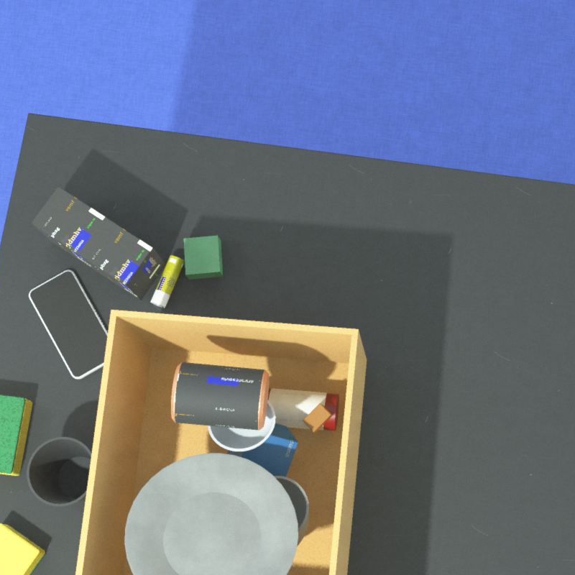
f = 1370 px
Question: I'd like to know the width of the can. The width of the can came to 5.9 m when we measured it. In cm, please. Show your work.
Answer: 5.9 m can't be right, so I'll go by the picture.
Distance from the camera ≈ 164.6 cm
Edge pixels: (217, 425), (222, 366)
Span in pixels = √((222 − 217)² + (425 − 366)²) = 59 px
Physical span = distance from the camera × span in pixels / focal length = 164.6 × 59 / 1370 = 7.1 cm
